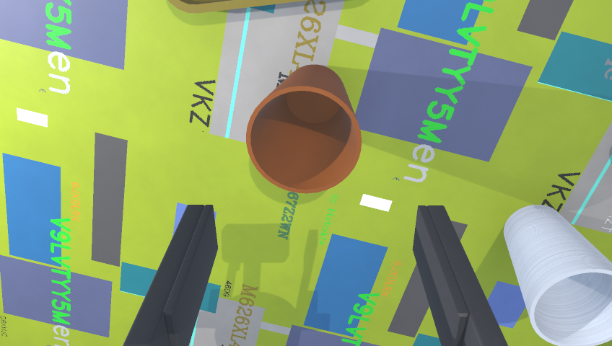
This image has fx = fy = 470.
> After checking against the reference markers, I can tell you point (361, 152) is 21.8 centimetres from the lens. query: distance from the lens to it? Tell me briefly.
That's given as 21.8 centimetres.
